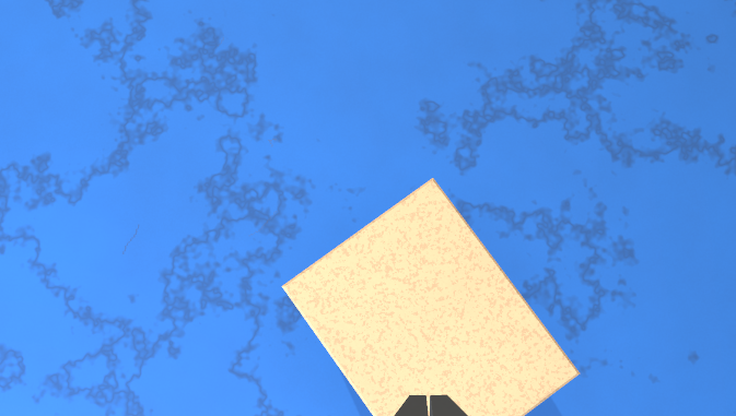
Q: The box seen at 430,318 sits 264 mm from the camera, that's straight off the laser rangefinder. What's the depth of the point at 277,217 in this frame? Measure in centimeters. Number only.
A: 36.1
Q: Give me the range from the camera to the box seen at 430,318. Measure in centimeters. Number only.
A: 26.4
